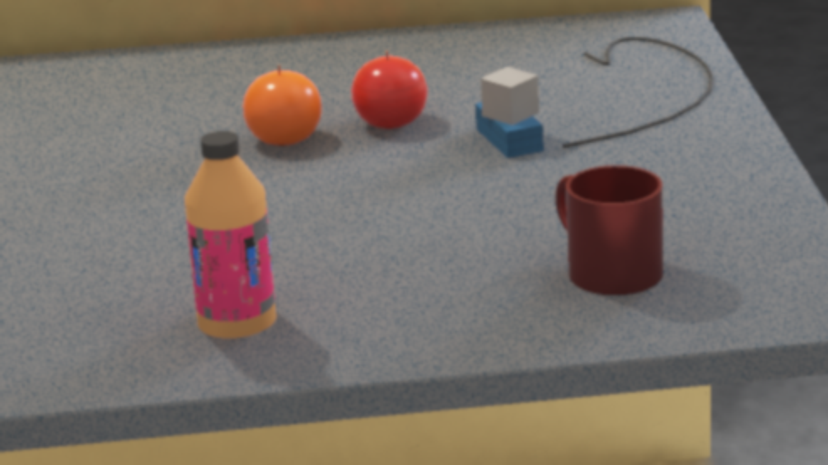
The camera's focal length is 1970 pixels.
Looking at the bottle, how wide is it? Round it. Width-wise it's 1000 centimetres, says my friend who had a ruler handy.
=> 1000 centimetres can't be right. It looks like about 6 centimetres.
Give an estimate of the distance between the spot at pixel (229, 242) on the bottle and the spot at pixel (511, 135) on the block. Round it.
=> 42 centimetres
